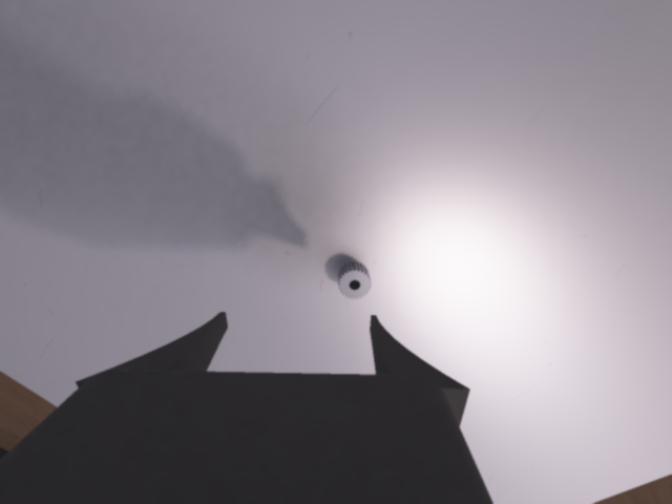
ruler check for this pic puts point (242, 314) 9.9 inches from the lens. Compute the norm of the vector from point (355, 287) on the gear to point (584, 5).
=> 9.8 inches
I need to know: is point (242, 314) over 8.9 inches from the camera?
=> yes
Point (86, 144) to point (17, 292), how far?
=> 6.6 inches
